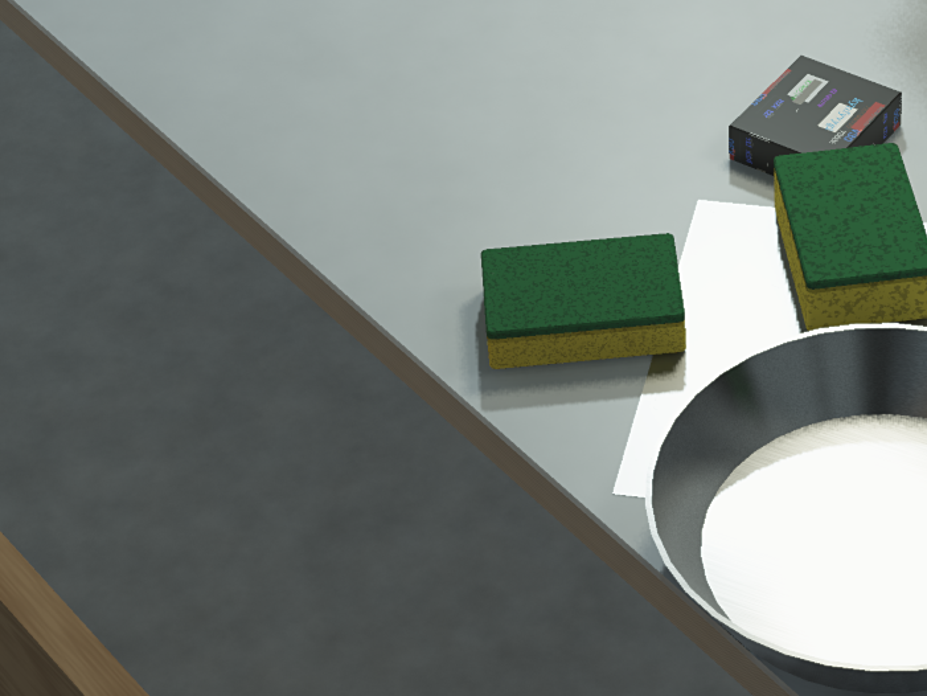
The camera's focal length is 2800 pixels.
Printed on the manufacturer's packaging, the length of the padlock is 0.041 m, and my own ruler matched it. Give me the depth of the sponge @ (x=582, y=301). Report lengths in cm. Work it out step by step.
Real size ≈ 10.7 cm
Opposite edges: (485, 309), (681, 291)
Size in pixels = √((681 − 485)² + (309 − 291)²) = 197 px
Distance = focal length × real size / size in pixels = 2800 × 10.7 / 197 = 152.1 cm
